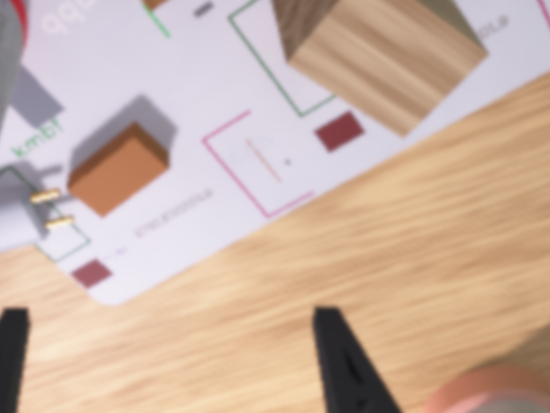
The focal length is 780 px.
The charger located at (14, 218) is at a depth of 15.4 inches.
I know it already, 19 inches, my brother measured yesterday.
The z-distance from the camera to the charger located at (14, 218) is 19 inches.
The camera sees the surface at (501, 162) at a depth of 20.8 inches.
